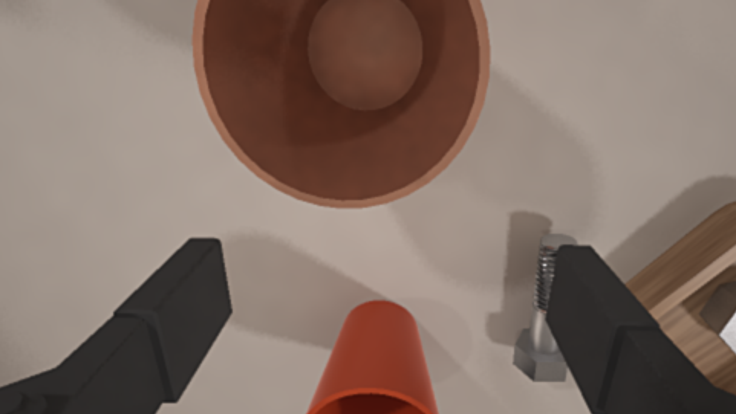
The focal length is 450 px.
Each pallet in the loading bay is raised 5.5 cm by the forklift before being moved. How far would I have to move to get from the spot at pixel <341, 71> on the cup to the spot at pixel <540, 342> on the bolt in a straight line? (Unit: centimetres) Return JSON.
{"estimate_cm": 18.7}

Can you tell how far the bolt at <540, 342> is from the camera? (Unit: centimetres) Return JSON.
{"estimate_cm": 25.2}

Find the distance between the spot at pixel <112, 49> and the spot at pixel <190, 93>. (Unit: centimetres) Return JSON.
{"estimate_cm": 4.1}

